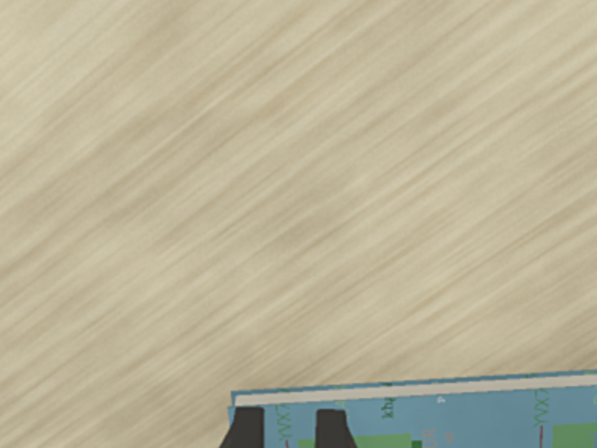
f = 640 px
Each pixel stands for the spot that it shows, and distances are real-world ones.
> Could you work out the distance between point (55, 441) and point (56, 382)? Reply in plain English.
Around 2.5 cm.
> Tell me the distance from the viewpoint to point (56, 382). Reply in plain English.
I'd say 22.9 cm.
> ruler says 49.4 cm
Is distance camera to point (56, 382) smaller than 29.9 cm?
No
